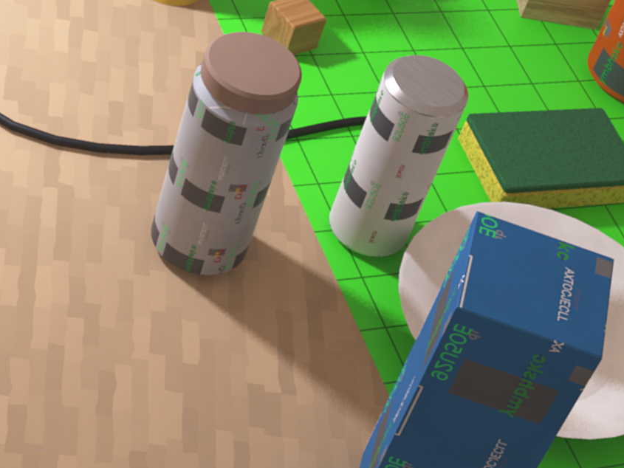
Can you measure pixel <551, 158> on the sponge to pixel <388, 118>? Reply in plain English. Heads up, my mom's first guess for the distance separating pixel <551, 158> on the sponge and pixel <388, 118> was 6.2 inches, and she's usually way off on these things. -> 7.7 inches
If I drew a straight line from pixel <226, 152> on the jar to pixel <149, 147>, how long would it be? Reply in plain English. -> Around 5.8 inches, point to point.
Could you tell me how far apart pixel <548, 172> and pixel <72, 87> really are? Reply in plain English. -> It comes to 12.8 inches.
